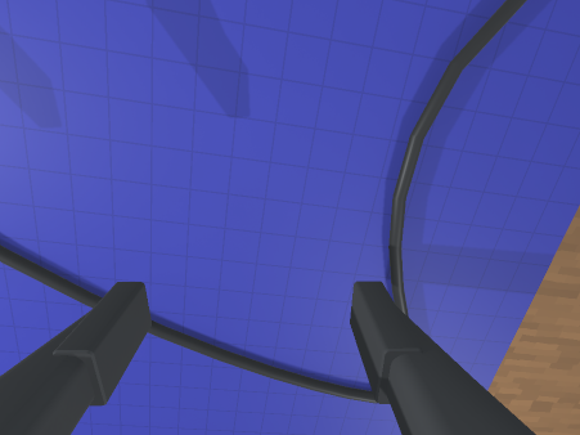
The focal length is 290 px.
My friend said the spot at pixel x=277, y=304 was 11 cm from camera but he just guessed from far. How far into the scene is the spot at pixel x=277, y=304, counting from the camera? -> 17.2 cm
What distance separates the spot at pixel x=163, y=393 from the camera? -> 18.9 cm
